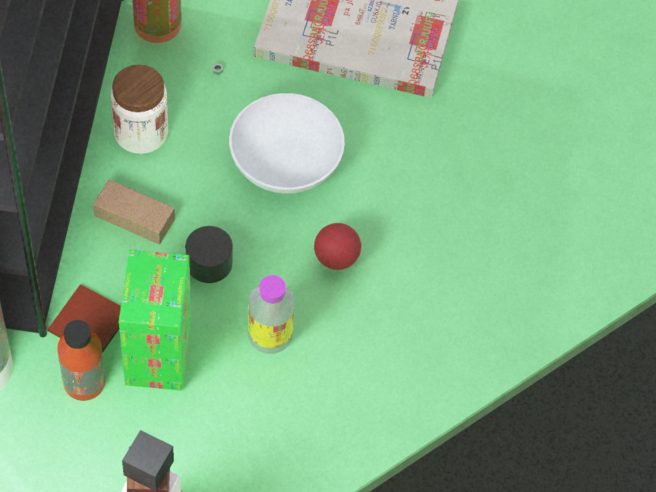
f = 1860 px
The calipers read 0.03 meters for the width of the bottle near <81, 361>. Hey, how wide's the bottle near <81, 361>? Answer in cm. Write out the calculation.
Physical size ≈ 3.0 cm (from the question)
Answer: 3.0 cm
